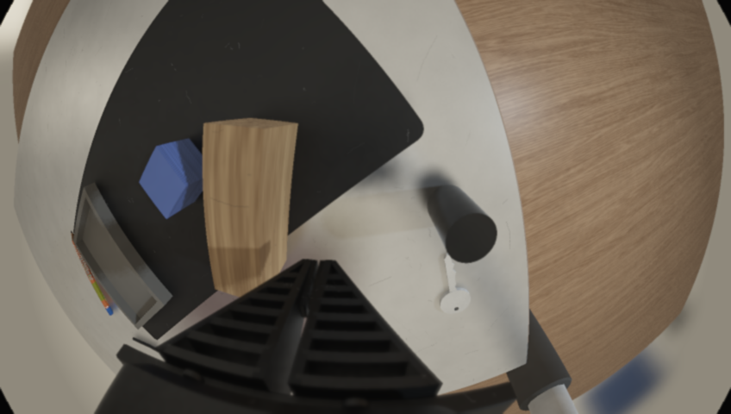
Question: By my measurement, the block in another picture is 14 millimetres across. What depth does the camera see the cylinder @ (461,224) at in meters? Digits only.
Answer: 0.108

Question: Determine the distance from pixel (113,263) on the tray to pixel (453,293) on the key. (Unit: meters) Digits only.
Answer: 0.366

